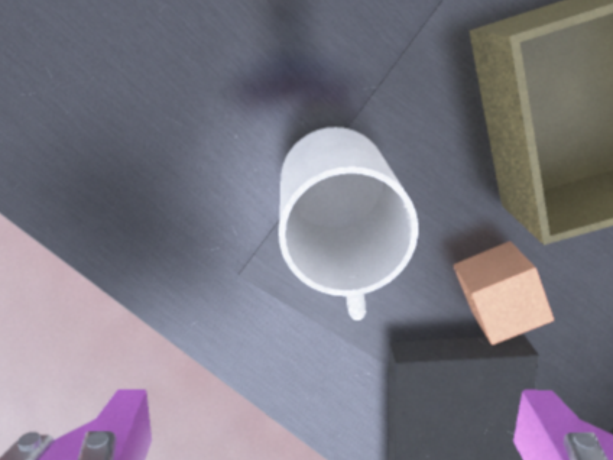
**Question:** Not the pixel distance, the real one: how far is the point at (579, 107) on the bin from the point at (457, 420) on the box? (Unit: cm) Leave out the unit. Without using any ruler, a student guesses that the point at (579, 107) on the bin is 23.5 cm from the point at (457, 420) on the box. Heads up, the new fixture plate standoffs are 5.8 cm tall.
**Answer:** 24.8

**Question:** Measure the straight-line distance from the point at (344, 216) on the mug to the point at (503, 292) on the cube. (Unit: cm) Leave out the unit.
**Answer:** 12

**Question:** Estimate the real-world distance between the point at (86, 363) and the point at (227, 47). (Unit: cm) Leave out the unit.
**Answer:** 59.1

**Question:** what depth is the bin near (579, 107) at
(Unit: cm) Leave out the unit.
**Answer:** 37.7

